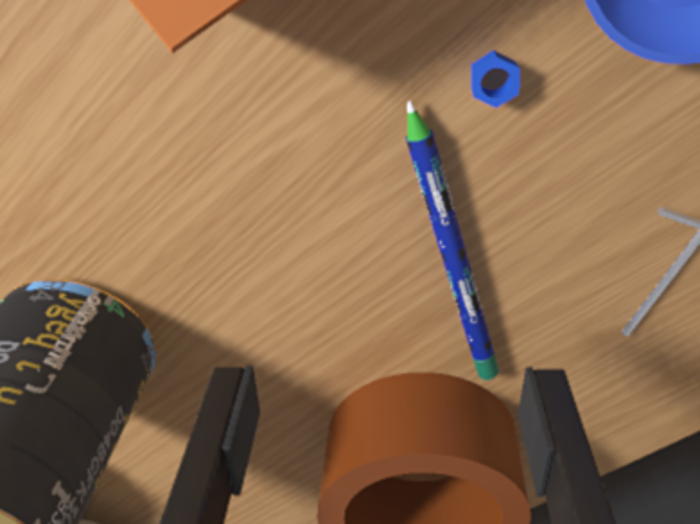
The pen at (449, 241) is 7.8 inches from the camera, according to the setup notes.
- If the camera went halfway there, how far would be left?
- It works out to 3.9 inches.
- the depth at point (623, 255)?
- It's 8.1 inches away.
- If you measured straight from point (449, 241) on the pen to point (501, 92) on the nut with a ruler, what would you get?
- It comes to 2 inches.
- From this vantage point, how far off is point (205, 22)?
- The camera is 5.2 inches from point (205, 22).
